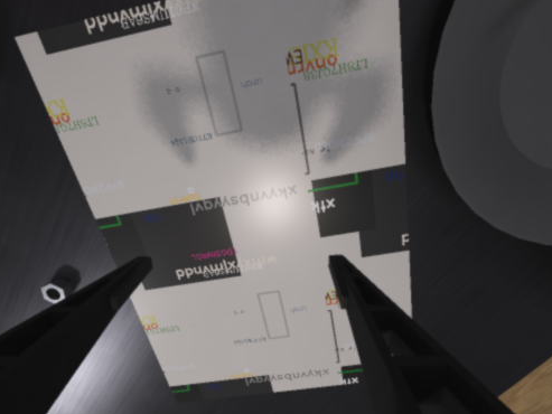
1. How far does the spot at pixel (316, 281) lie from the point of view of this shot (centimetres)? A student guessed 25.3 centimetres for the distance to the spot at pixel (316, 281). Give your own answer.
21.1 centimetres.
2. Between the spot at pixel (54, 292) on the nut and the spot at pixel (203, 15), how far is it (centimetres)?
22.2 centimetres.
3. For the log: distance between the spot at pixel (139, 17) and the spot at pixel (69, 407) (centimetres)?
33.3 centimetres.
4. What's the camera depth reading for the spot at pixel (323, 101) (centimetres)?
16.7 centimetres.
